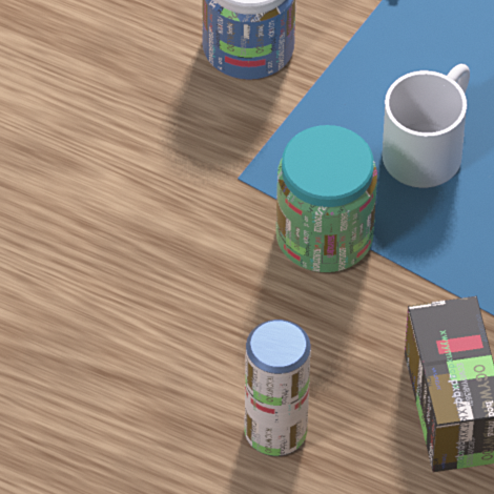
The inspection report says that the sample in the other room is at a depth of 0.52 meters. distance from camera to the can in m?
It's about 3.47 meters away.

